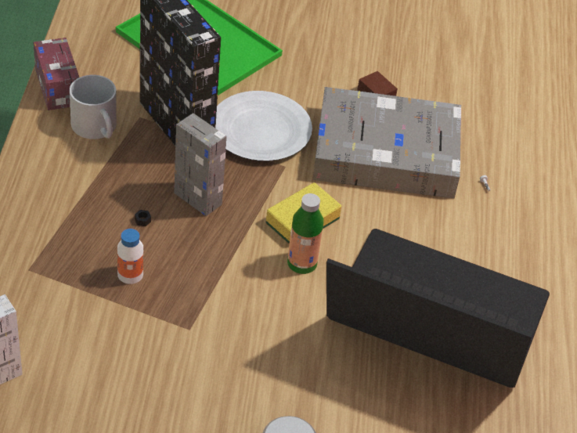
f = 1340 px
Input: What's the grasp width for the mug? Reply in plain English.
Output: Width-wise, the mug comes in at 0.08 meters.
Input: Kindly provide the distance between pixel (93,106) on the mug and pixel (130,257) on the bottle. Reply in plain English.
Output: Pixel (93,106) on the mug and pixel (130,257) on the bottle are 0.36 meters apart.
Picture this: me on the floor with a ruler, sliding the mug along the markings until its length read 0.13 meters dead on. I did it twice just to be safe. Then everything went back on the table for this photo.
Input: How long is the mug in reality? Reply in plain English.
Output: Along its longest axis, the mug measures 0.13 meters.
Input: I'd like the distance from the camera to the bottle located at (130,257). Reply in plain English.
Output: The z-distance from the camera to the bottle located at (130,257) is 2.38 meters.
